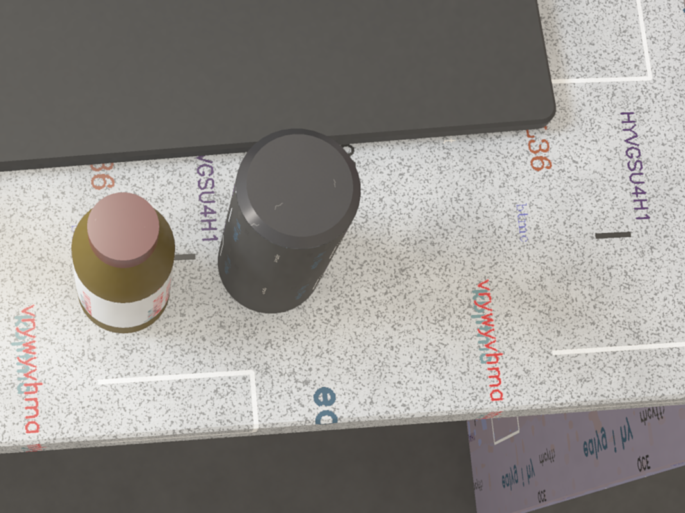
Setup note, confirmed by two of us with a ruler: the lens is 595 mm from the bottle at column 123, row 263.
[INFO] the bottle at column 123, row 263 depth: 595 mm
